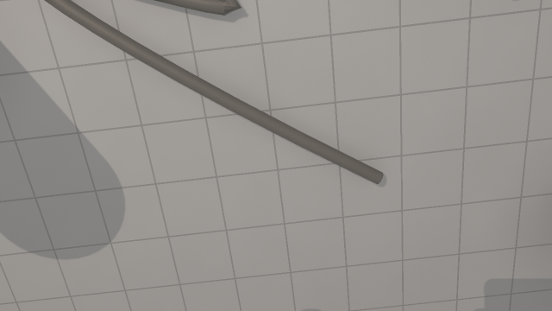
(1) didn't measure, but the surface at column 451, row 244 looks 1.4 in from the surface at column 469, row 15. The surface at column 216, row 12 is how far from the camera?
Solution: about 7.3 in
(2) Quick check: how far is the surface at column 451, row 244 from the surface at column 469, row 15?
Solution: about 4.8 in
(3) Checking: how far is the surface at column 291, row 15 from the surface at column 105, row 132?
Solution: about 4.2 in
